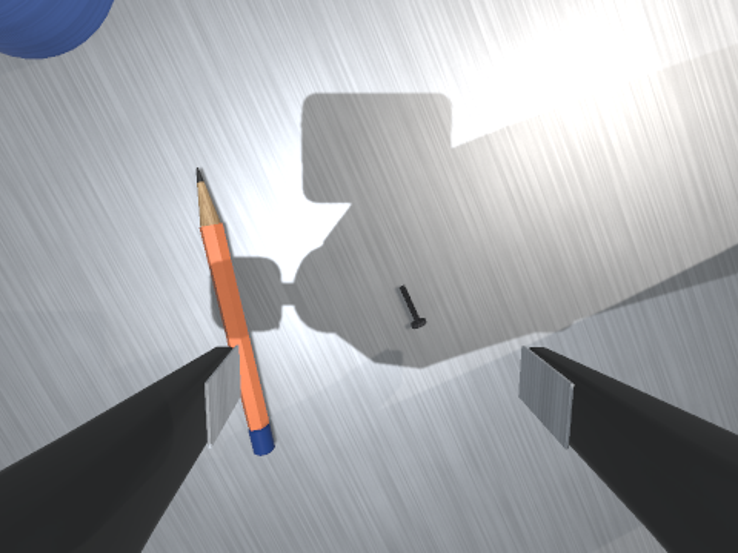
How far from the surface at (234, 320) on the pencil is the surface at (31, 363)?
Around 10.2 cm.
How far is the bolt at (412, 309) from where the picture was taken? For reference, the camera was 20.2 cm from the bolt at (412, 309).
20.2 cm.
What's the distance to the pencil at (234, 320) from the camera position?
Around 19.4 cm.
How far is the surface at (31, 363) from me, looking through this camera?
Around 20.3 cm.
